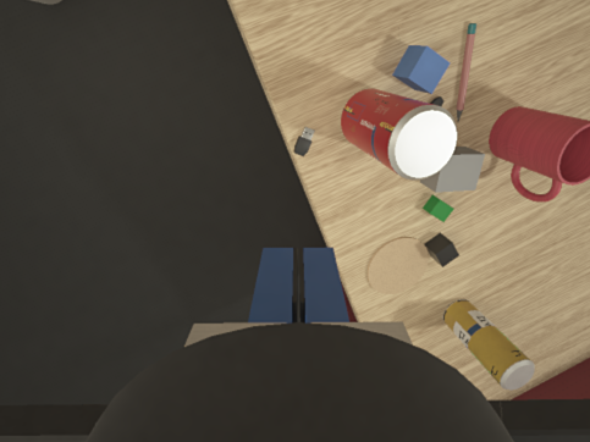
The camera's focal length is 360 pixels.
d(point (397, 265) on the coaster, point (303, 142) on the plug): 23.7 cm
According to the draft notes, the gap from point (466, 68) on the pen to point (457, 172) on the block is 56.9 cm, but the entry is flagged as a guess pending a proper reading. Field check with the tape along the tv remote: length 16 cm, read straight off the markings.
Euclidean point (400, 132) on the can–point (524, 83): 26.8 cm
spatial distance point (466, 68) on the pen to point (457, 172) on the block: 11.9 cm
